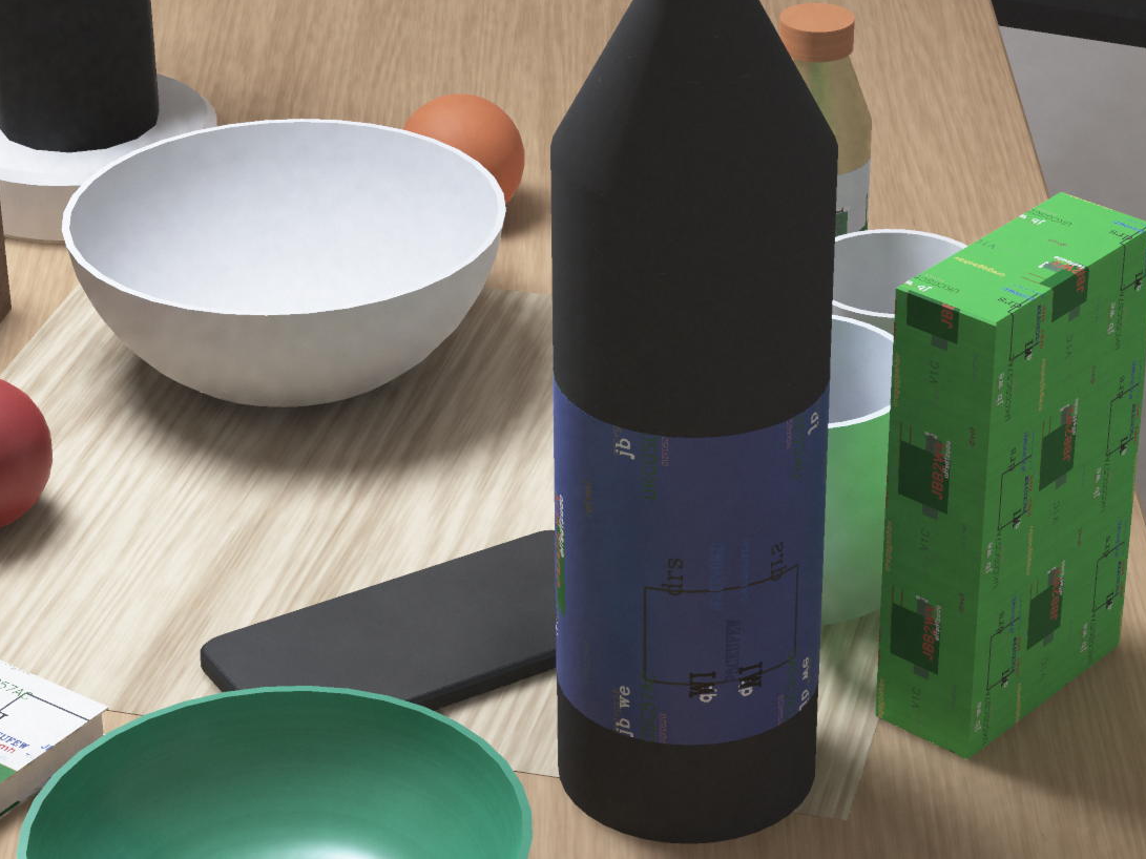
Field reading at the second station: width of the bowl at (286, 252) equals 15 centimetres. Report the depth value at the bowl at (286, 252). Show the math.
Actual span = 15.0 cm (your figure)
Edges: (74, 271), (496, 254)
Span in the image = sqrt((496 - 74)^2 + (271 - 254)^2) = 422 px
Focal length: about 3210 px
Depth = focal length * actual span / span in the image = 3210 * 15.0 / 422 = 114.1 cm
